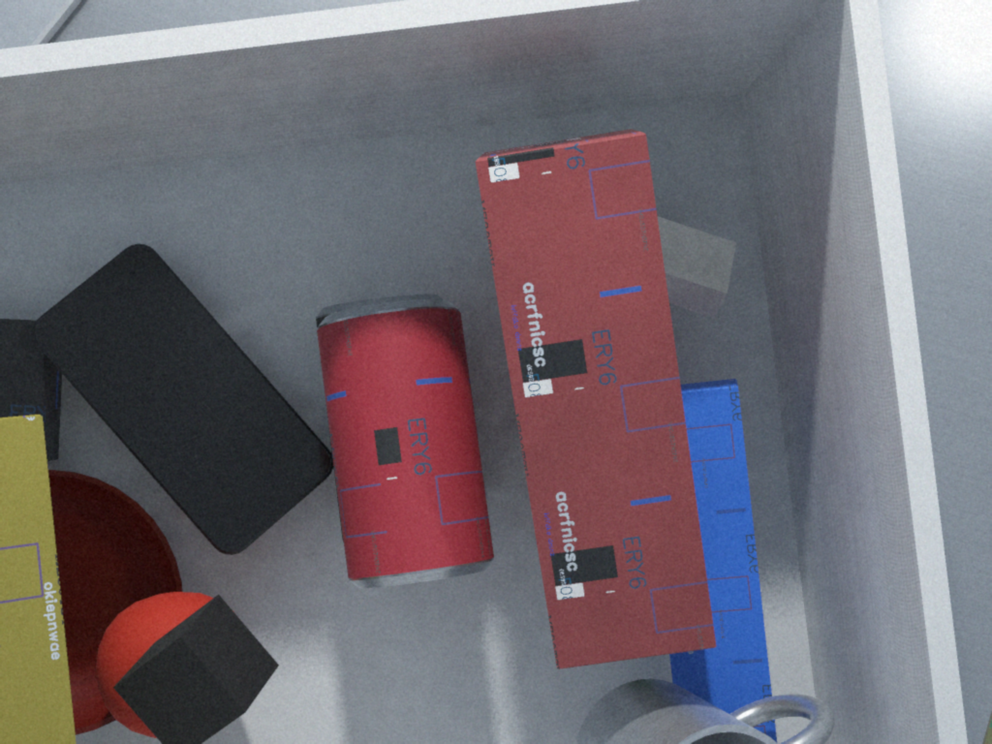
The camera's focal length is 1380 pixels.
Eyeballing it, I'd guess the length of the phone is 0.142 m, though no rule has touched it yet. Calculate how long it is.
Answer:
0.155 m
